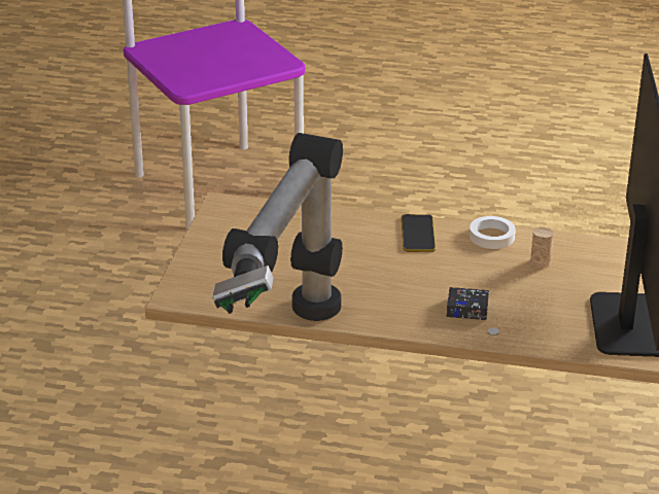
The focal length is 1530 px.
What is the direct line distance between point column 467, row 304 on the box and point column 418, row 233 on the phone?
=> Roughly 1.1 ft in a straight line.
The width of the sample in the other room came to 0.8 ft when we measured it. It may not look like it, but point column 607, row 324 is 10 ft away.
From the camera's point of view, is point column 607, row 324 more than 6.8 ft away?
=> Yes.
